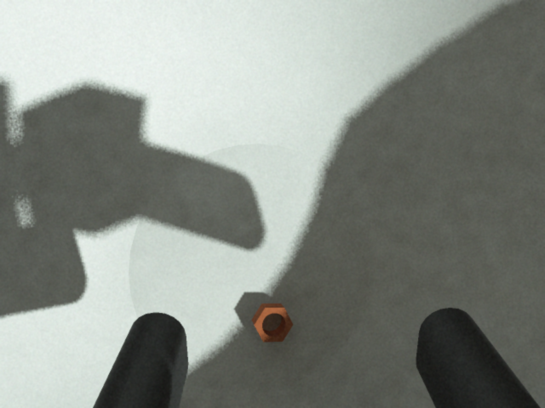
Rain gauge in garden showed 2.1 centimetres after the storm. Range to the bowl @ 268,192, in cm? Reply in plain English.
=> 13.2 centimetres.
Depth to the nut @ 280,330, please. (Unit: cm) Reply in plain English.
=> The camera is 13.1 centimetres from the nut @ 280,330.
